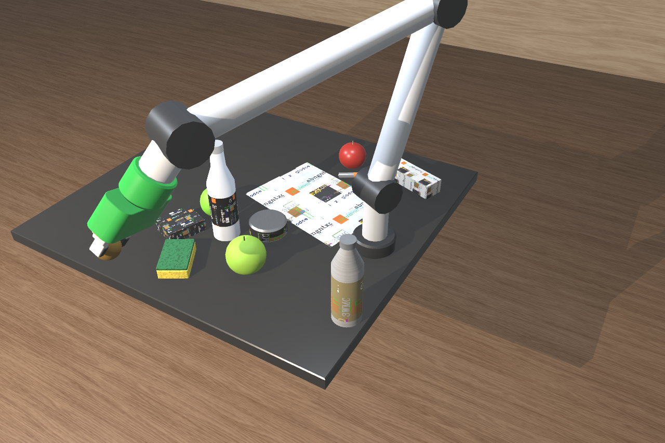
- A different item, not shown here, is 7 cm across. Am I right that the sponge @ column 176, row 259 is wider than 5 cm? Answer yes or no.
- Yes
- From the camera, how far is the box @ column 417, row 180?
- 148 cm
